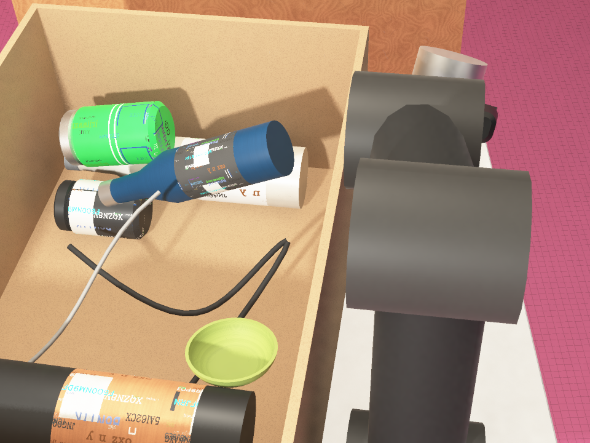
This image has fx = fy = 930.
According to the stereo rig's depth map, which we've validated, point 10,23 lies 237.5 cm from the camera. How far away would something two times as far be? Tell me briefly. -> That comes to 475 cm.
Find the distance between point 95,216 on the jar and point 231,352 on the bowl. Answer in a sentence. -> A string stretched from point 95,216 on the jar to point 231,352 on the bowl would measure 30.2 cm.
